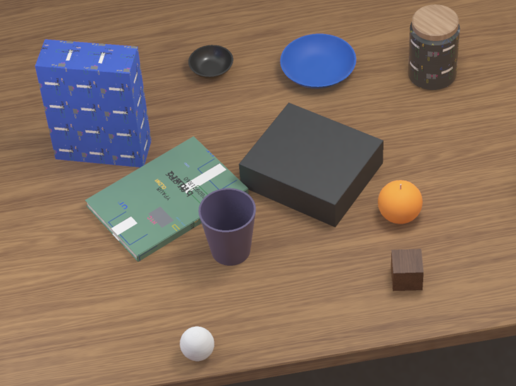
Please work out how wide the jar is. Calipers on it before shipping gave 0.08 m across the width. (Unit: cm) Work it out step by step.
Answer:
Actual size ≈ 8.0 cm, as given
There's nothing to calculate: the width is 8.0 cm.
